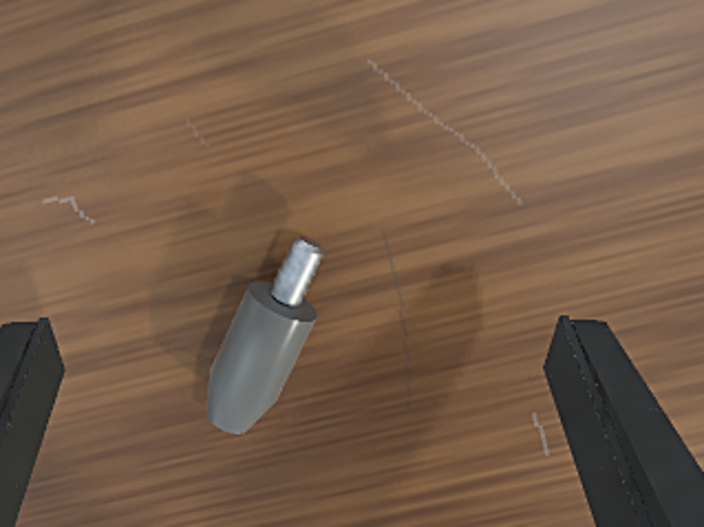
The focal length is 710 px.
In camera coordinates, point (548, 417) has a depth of 5.2 inches.
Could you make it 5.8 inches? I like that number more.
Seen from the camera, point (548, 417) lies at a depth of 5.2 inches.
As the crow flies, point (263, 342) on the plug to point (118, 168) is 1.5 inches.
